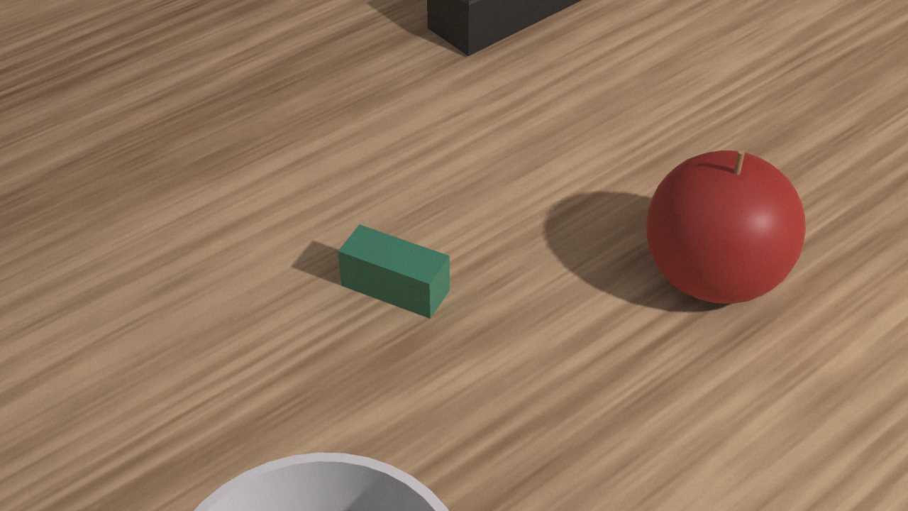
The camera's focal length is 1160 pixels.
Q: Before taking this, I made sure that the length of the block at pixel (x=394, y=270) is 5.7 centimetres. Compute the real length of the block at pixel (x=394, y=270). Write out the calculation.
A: True size ≈ 5.7 cm (your figure)
Answer: 5.7 cm
